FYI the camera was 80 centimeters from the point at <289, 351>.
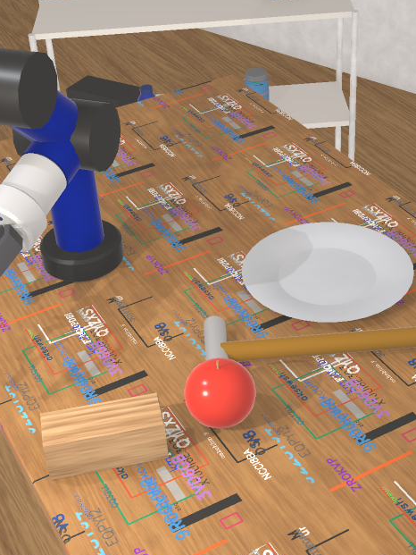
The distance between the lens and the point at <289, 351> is 80 centimeters.
